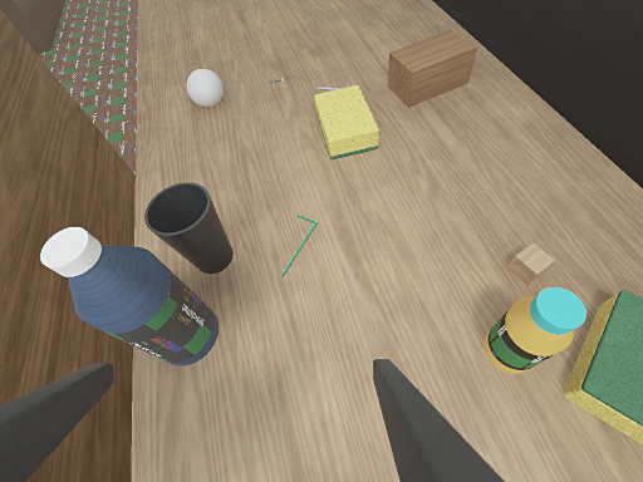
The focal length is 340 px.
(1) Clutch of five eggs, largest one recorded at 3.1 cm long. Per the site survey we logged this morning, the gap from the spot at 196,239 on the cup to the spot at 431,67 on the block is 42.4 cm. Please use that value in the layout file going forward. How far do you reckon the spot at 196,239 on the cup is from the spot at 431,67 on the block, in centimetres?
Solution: No need to estimate: it's 42.4 cm.
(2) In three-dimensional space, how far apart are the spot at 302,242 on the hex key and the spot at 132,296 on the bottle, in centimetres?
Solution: I get 21.9 cm.
